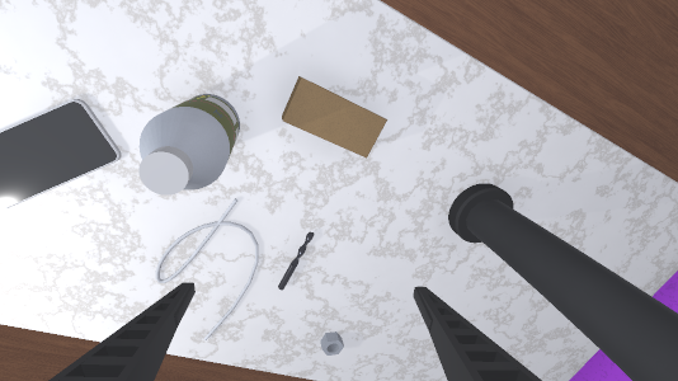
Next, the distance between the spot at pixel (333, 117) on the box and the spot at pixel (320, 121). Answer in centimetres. I get 1.5 cm.
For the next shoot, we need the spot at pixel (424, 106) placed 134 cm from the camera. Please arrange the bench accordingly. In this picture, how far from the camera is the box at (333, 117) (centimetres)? It's about 32.3 cm away.
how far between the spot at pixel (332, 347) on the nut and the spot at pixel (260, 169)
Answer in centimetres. ~33.4 cm
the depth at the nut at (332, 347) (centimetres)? It's 50.7 cm away.
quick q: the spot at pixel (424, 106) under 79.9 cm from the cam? Yes
